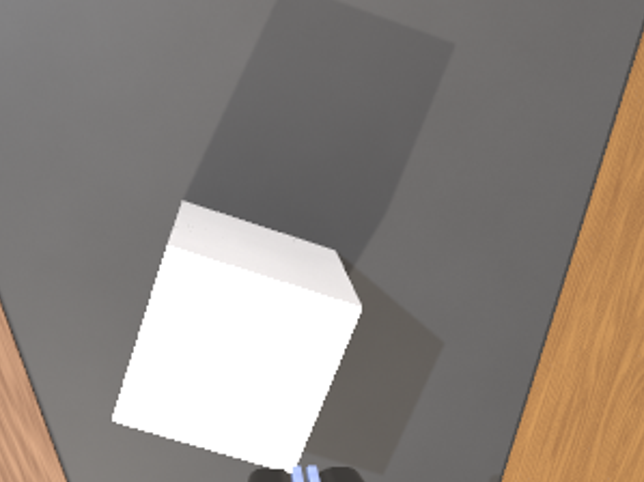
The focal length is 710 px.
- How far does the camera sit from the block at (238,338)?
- Roughly 14.3 centimeters.
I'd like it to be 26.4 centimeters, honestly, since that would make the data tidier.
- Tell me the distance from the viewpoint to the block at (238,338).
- Roughly 14.3 centimeters.
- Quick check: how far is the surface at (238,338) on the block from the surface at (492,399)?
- Roughly 8.8 centimeters.
